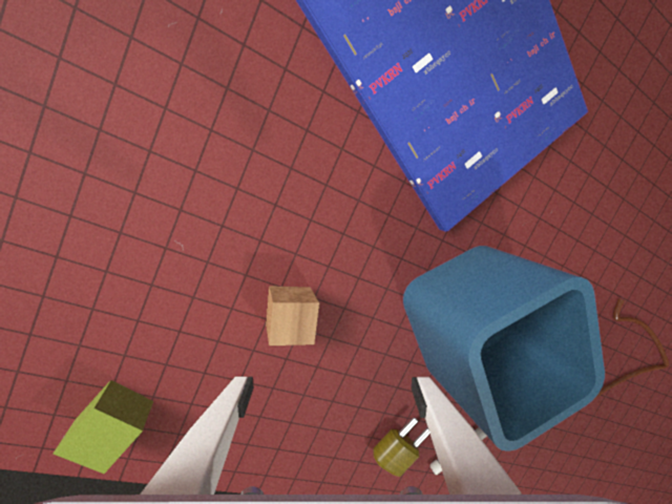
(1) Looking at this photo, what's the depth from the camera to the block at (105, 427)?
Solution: 181 mm
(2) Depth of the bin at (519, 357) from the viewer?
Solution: 253 mm
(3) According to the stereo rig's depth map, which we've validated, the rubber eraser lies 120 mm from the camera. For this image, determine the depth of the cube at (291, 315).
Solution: 192 mm
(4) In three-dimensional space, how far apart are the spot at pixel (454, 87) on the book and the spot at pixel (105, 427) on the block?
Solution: 285 mm
